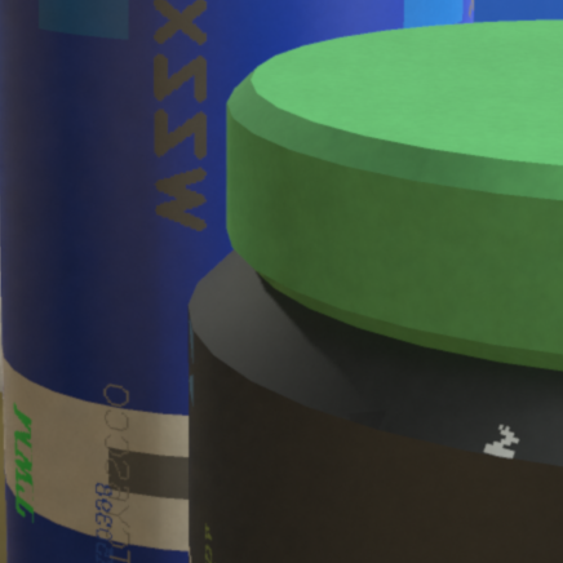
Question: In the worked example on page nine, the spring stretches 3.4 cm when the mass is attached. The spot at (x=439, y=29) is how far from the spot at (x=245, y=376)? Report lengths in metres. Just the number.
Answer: 0.056

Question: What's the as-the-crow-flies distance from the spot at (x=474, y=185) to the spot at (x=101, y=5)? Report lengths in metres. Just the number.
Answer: 0.126

